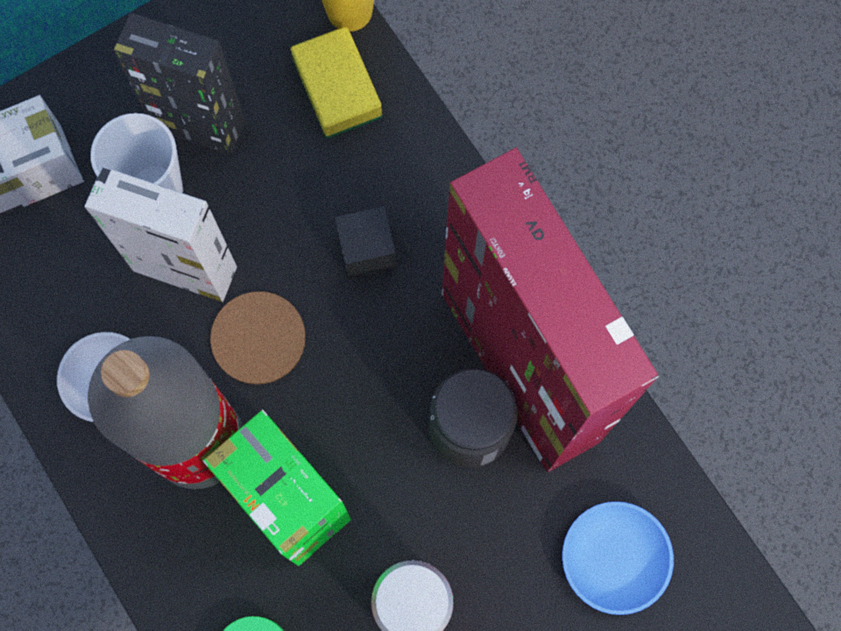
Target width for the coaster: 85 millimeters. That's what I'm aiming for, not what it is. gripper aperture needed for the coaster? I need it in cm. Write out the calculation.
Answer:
Depth ≈ 120.5 cm
Edge pixels: (224, 371), (291, 304)
Size in the image = √((291 - 224)² + (371 - 304)²) = 95 px
Focal length ≈ 1280 px
Physical size = depth · size in the image / focal length = 120.5 · 95 / 1280 = 8.9 cm
